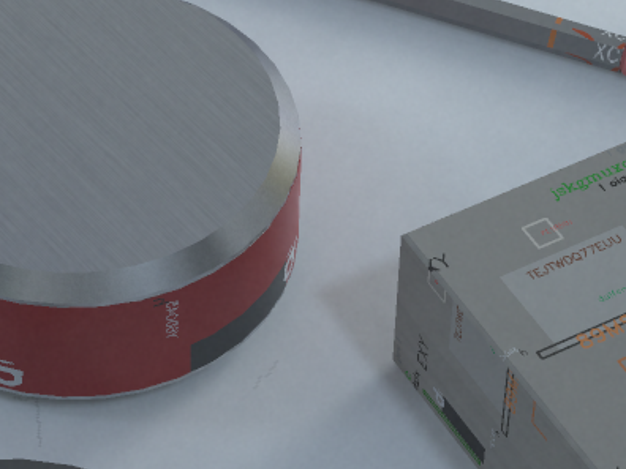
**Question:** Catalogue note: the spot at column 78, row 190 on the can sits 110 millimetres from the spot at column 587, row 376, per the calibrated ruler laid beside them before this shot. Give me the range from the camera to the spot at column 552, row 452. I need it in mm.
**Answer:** approx. 634 mm

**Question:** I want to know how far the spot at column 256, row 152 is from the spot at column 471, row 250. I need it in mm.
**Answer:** approx. 51 mm

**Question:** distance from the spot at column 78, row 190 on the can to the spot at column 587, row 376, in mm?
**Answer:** 110 mm

